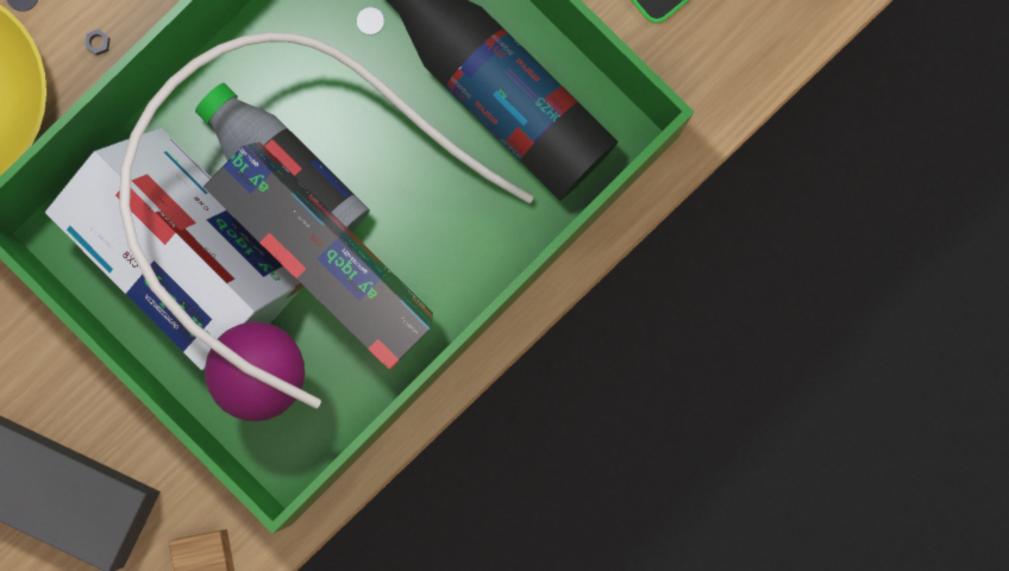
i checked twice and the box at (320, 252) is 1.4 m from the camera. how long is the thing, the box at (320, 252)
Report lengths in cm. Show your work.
Depth ~ 140.0 cm (given)
Edges: (227, 160), (414, 344)
Size in pixels = sqrt((414 - 227)**2 + (344 - 160)**2) = 262 px
Focal length ~ 2020 px
True size = depth * size in pixels / focal length = 140.0 * 262 / 2020 = 18.2 cm
